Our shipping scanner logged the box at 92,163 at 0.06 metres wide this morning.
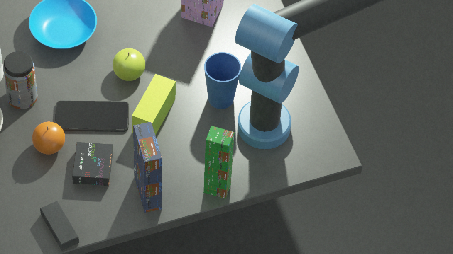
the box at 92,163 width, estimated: 0.06 metres
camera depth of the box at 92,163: 2.6 metres
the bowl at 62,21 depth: 2.79 metres
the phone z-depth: 2.67 metres
